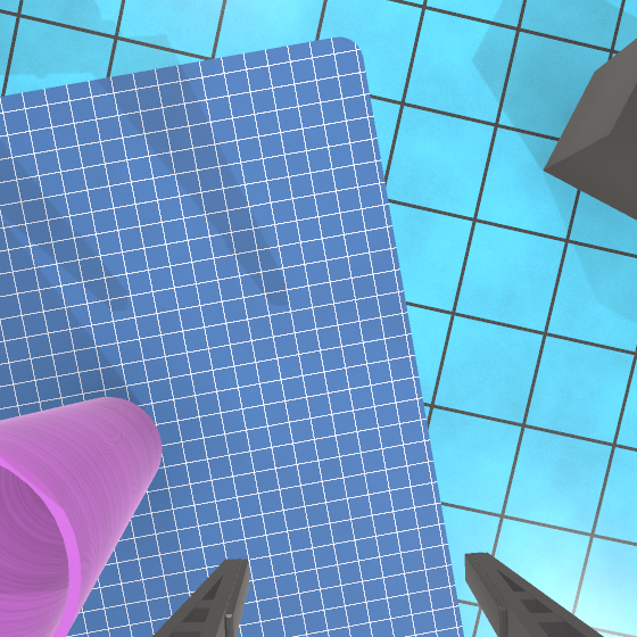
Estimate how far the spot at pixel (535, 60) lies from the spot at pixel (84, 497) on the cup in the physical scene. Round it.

approx 25 cm

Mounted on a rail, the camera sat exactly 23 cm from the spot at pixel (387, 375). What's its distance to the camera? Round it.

No need to estimate: it's 23 cm.

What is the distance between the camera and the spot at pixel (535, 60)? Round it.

The depth is 23 cm.

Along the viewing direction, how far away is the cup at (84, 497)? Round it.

That's 14 cm.

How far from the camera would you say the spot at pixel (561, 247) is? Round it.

Depth: 23 cm.

